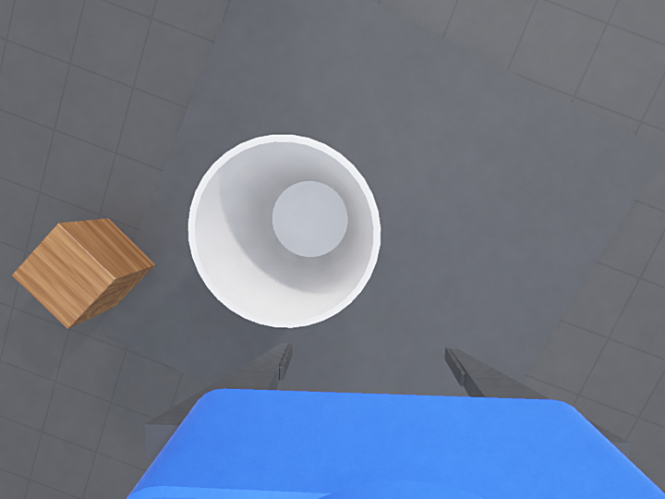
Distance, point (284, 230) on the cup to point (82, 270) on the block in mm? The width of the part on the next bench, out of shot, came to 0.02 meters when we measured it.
137 mm
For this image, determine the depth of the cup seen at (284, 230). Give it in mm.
281 mm
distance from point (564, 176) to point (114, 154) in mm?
339 mm
